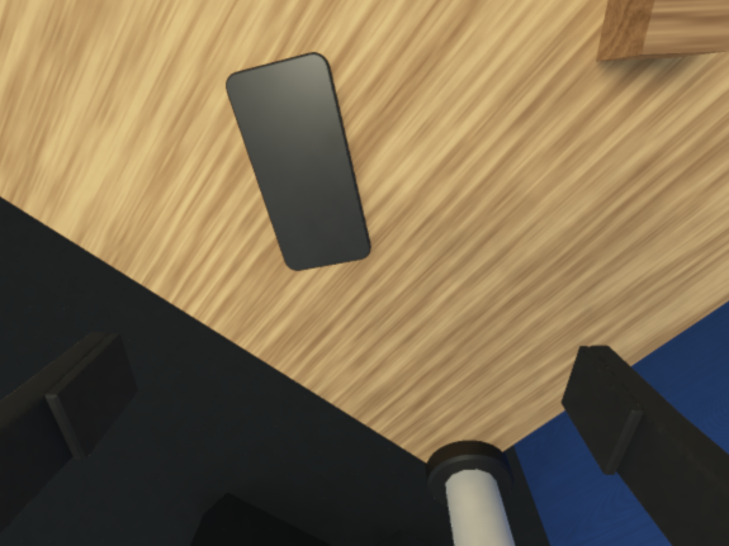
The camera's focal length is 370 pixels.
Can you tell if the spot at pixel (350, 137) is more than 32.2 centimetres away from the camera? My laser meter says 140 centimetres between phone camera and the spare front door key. Nope.
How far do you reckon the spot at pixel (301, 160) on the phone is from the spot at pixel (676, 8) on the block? 22.4 centimetres or so.
